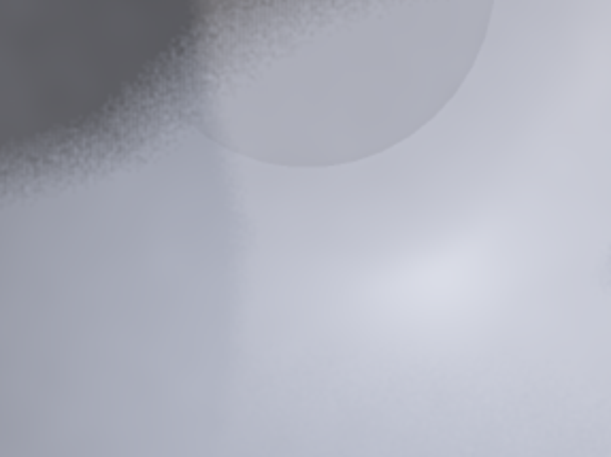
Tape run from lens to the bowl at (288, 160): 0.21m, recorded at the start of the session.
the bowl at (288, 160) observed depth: 0.21m
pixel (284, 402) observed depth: 0.2m
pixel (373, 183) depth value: 0.21m
